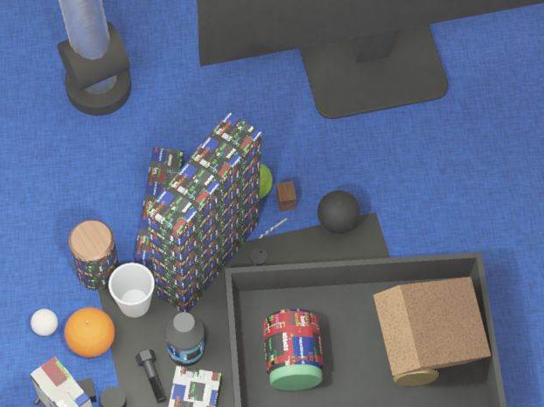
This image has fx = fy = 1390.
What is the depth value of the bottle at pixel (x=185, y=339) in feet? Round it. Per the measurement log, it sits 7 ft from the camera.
7 ft.
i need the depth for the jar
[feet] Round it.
7 ft.
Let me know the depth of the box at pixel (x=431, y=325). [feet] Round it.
7 ft.
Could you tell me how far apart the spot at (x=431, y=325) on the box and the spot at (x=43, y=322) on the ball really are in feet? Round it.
2 ft.
